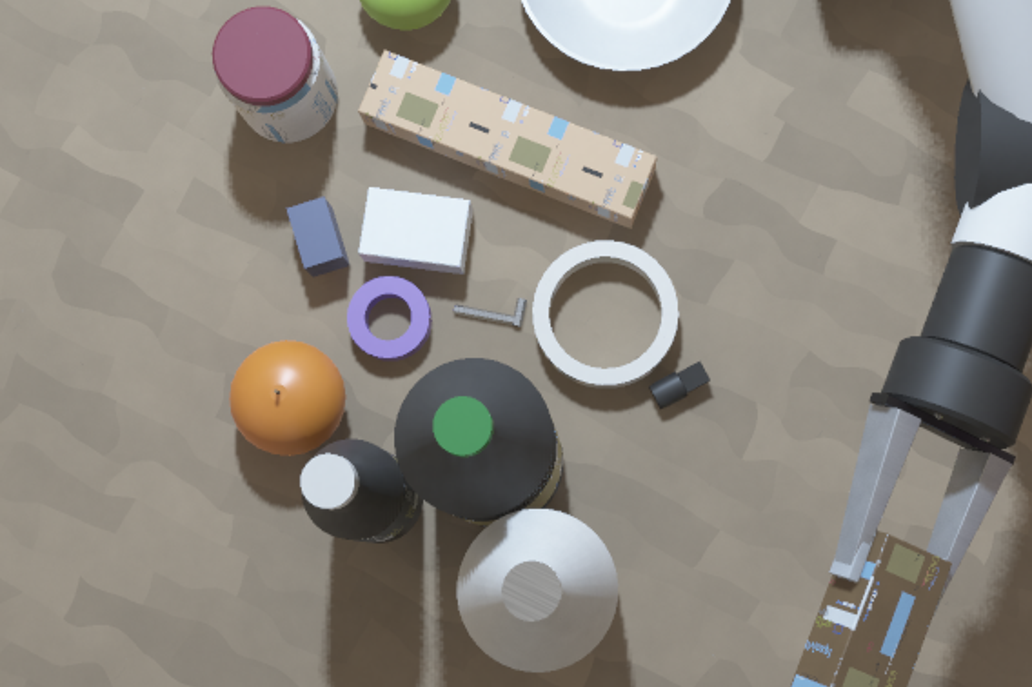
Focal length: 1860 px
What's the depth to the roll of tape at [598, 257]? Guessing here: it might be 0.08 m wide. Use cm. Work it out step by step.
Real size ≈ 9.6 cm
Edges: (533, 314), (676, 314)
Apparent size = 676 - 533 = 143 px
Distance = focal length × real size / apparent size = 1860 × 9.6 / 143 = 124.9 cm
